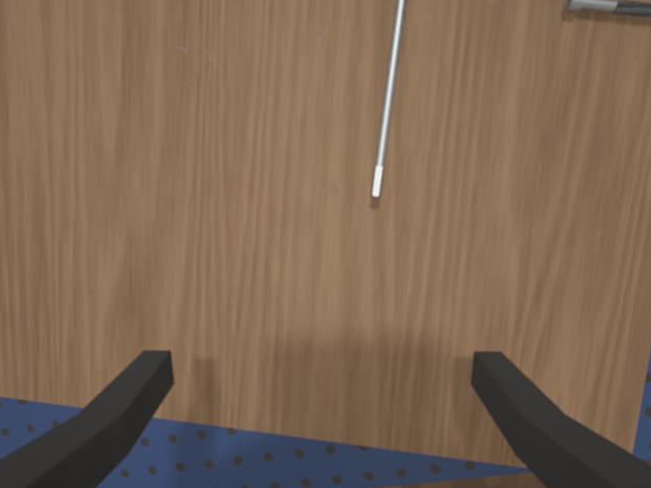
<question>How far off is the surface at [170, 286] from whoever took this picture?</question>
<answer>About 152 millimeters.</answer>
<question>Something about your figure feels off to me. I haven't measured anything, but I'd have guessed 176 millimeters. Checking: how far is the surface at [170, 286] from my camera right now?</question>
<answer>About 152 millimeters.</answer>
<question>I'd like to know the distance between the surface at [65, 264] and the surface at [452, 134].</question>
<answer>About 161 millimeters.</answer>
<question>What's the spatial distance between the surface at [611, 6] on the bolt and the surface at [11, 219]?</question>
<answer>About 232 millimeters.</answer>
